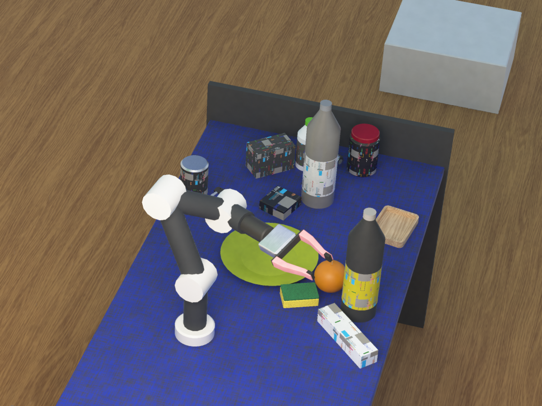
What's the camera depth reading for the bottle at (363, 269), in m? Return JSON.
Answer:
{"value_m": 3.67}
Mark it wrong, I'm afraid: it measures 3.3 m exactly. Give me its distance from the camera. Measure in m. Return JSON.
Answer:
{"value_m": 3.3}
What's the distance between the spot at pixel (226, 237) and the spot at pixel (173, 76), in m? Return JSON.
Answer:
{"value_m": 1.62}
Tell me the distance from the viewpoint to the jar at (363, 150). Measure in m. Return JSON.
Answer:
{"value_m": 3.76}
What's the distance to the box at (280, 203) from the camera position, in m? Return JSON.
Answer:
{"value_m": 3.67}
